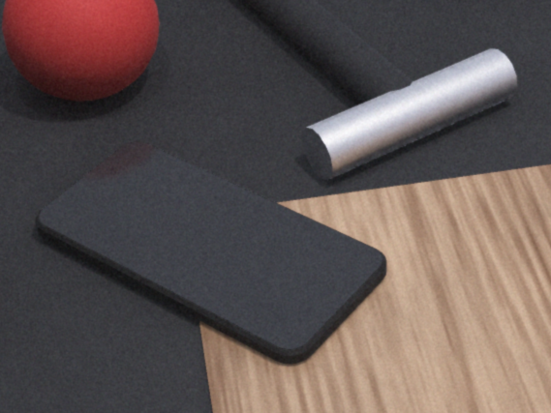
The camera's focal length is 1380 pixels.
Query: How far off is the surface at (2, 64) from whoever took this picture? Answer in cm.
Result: 74.3 centimetres
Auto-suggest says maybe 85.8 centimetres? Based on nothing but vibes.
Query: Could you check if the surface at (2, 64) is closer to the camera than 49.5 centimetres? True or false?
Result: false
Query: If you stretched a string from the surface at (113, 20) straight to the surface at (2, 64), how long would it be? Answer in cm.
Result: 10.1 centimetres
